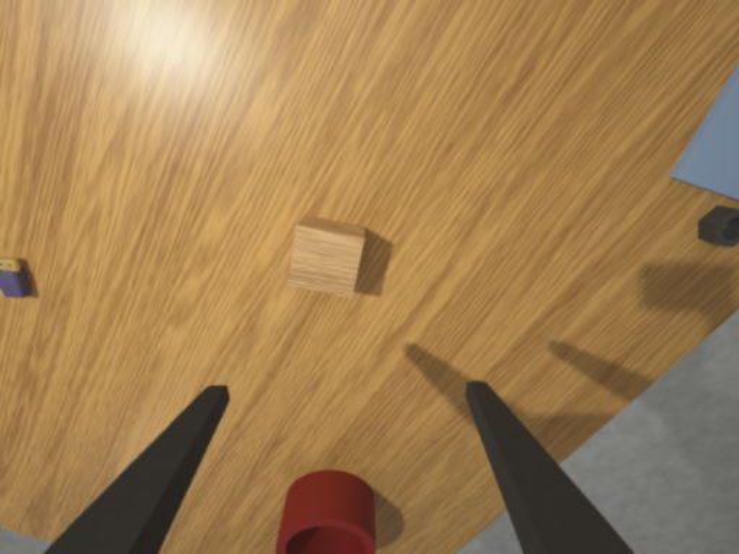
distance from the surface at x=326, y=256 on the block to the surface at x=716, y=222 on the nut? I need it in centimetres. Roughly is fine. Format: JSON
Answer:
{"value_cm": 27}
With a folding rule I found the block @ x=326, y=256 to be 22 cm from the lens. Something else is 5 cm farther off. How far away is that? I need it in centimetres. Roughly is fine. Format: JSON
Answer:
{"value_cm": 27}
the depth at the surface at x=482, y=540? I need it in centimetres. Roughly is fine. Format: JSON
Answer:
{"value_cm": 147}
